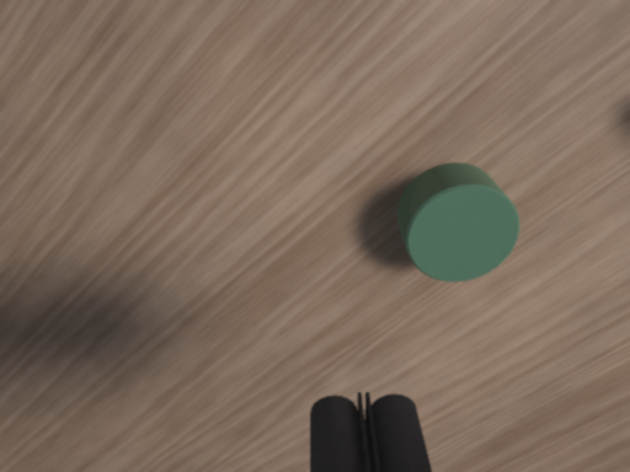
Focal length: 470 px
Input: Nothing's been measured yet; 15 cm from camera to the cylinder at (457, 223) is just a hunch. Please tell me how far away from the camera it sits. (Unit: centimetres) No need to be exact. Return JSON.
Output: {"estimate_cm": 20}
